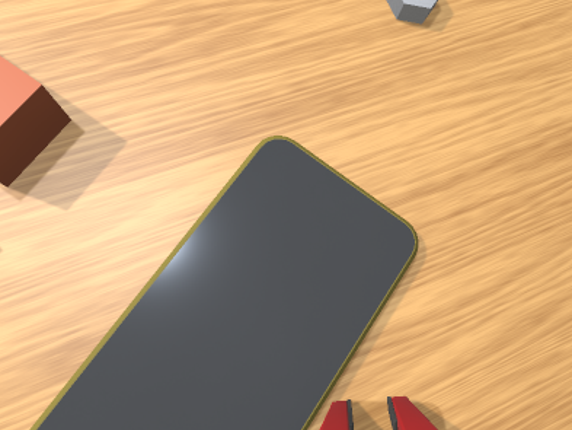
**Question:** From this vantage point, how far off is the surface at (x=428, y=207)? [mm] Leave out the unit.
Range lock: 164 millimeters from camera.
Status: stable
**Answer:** 164

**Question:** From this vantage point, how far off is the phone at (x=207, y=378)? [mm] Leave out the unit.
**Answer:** 138

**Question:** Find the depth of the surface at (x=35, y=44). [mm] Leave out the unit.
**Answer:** 167

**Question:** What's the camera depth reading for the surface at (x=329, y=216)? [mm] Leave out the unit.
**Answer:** 153

